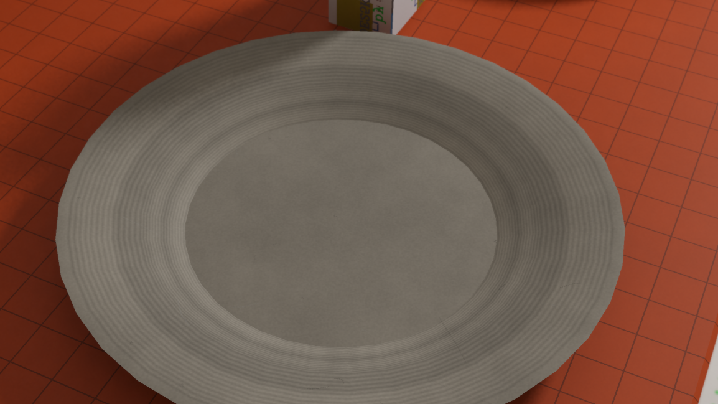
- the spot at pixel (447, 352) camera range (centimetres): 32
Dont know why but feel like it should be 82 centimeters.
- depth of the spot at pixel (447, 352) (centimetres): 32
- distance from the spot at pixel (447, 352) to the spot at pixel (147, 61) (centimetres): 19
